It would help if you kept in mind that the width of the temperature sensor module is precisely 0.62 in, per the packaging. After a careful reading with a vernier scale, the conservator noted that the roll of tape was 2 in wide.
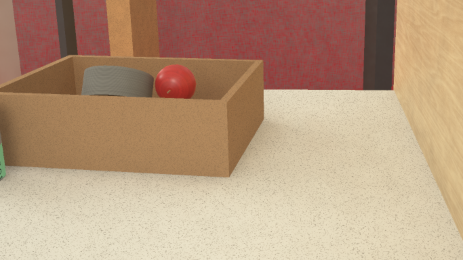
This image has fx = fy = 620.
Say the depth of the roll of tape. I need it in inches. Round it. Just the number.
42
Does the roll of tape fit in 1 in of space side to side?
no
